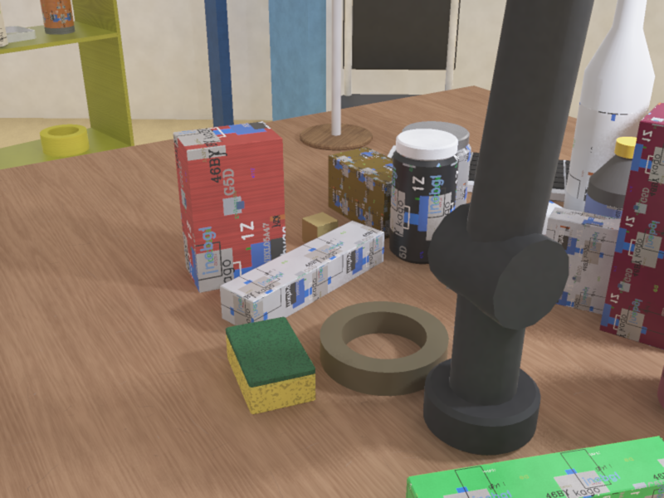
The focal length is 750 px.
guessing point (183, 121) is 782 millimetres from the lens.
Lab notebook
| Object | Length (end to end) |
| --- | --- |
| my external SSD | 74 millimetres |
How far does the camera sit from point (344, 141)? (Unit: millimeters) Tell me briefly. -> 1186 millimetres or so.
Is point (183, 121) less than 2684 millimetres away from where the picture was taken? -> no
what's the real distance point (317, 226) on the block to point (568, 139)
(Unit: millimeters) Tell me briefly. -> It's about 573 millimetres.
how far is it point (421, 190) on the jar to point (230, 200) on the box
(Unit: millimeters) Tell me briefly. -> It comes to 201 millimetres.
